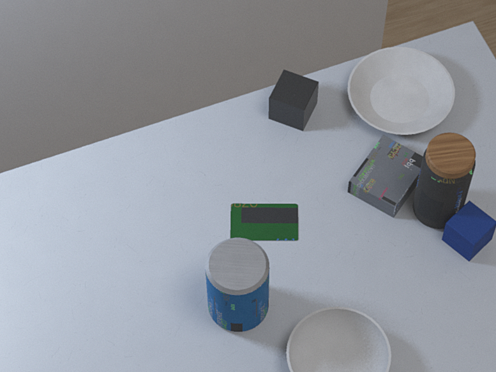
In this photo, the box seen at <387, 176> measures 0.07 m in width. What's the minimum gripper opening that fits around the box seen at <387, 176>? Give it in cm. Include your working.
True span = 7.0 cm (given)
Answer: 7.0 cm
